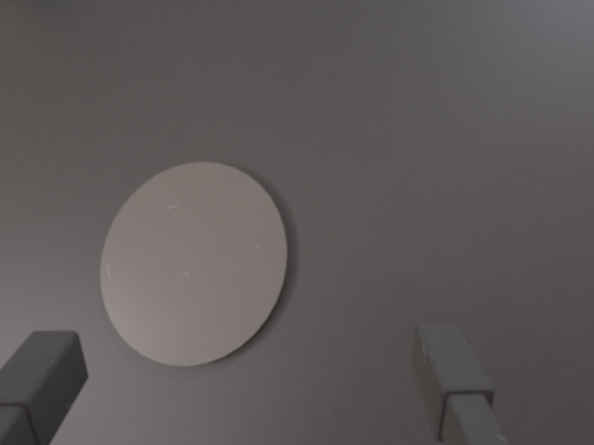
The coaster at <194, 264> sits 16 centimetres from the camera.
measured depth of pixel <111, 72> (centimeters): 19.5
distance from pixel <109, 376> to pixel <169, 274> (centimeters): 4.1
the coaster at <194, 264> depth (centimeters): 16
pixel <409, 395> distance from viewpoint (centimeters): 13.4
